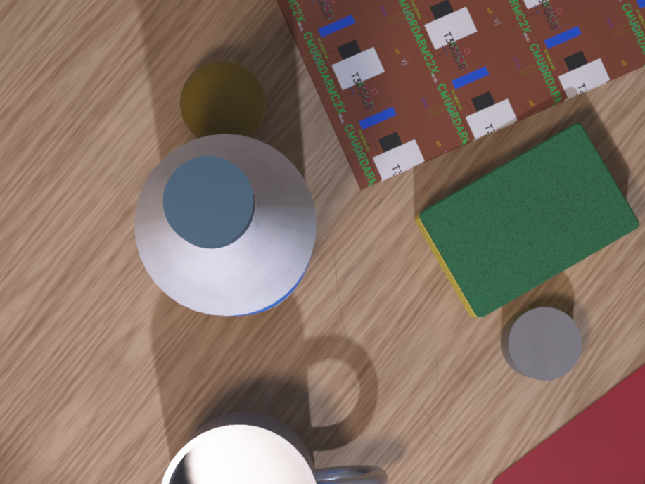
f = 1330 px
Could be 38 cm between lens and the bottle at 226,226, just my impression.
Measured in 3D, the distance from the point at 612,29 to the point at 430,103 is 11 cm.
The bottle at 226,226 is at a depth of 43.9 cm.
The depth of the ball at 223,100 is 69.6 cm.
